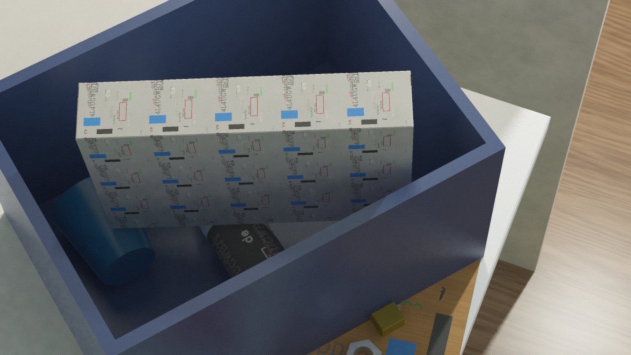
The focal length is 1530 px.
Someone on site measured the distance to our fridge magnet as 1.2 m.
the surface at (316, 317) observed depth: 1.45 m
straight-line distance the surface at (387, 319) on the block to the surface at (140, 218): 0.26 m
